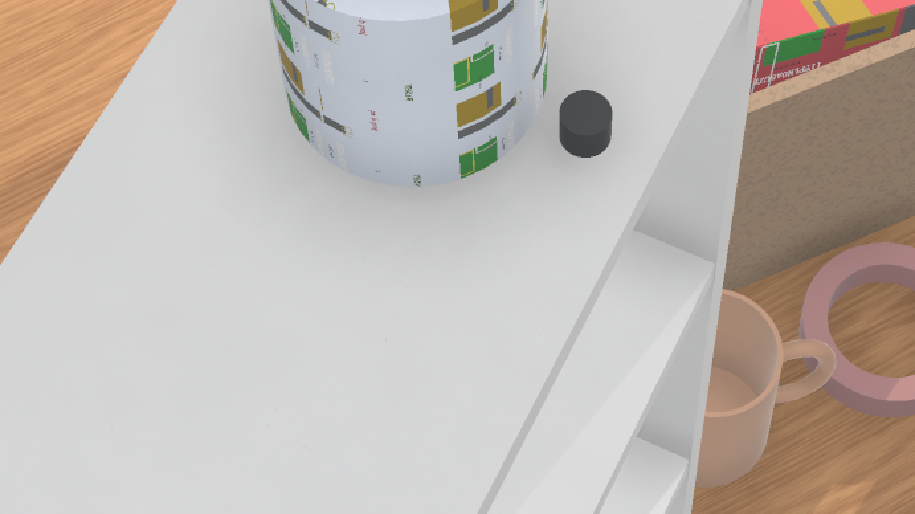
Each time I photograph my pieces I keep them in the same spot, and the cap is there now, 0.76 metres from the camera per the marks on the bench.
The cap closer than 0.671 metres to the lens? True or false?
False.
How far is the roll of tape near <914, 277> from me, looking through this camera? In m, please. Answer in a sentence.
The camera depth at the roll of tape near <914, 277> is 1.459 metres.
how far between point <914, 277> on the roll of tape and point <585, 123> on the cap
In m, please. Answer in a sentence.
Between point <914, 277> on the roll of tape and point <585, 123> on the cap, the distance is 0.736 metres.
